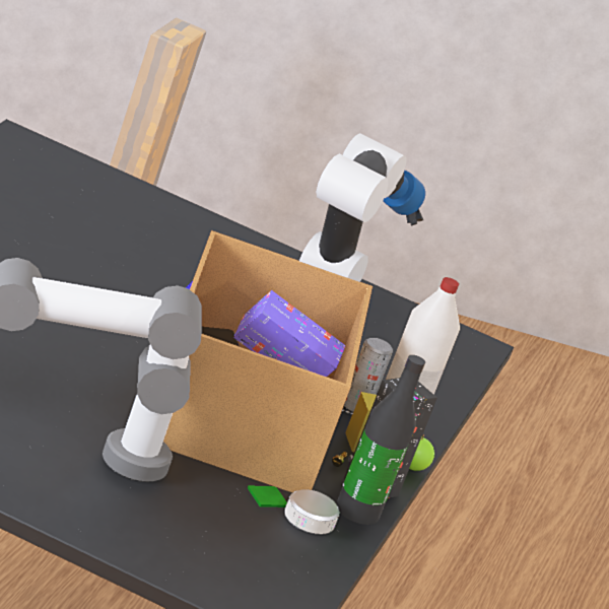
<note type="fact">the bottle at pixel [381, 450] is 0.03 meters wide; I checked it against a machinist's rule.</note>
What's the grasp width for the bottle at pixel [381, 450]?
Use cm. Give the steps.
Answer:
Real span = 3.0 cm (your figure)
Answer: 3.0 cm
